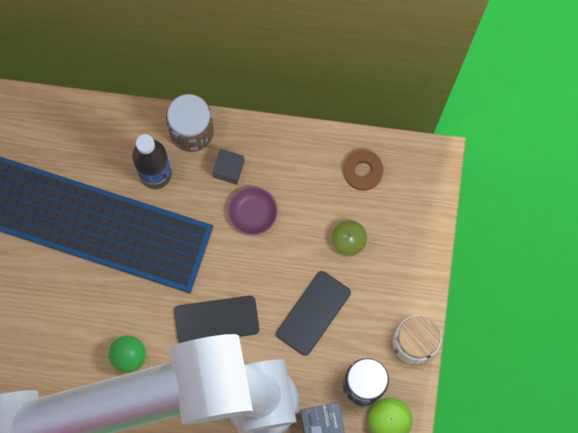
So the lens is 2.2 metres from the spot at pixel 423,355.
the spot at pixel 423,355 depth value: 2.2 metres
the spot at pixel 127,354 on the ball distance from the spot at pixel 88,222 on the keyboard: 0.2 metres
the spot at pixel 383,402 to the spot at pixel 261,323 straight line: 0.2 metres
